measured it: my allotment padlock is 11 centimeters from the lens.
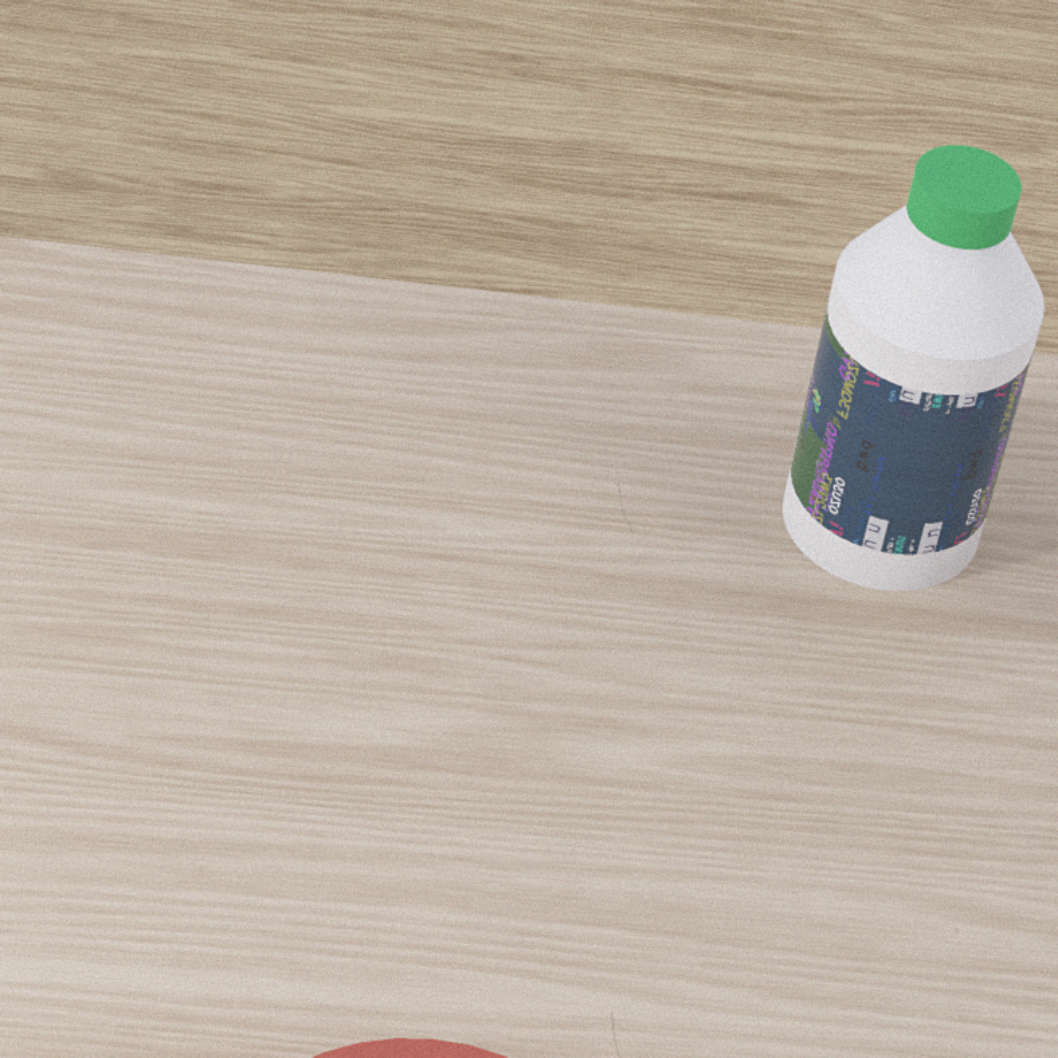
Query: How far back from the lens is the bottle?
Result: About 95.7 centimeters
